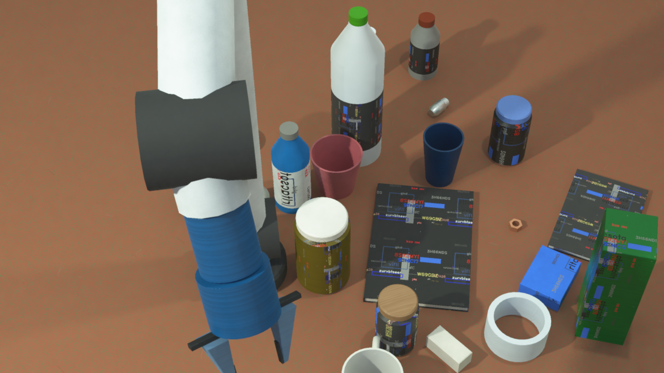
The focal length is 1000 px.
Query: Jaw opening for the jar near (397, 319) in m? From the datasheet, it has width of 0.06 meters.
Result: 0.06 meters
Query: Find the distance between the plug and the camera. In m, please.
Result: roughly 1.82 meters
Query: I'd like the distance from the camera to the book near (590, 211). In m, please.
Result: roughly 1.67 meters
